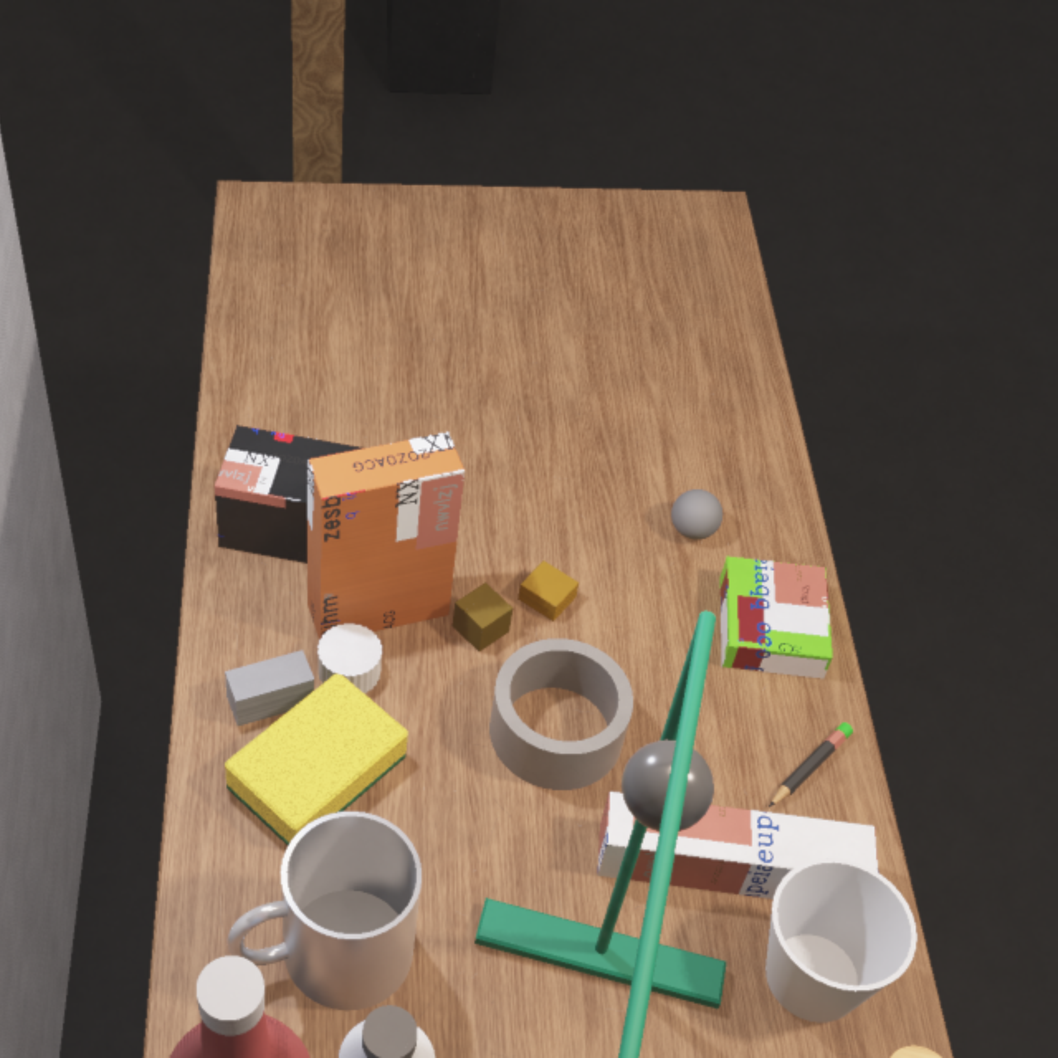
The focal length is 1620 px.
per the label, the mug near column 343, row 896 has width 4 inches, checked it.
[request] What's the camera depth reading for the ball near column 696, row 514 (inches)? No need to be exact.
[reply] 55 inches
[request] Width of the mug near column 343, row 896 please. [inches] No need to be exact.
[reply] 4 inches
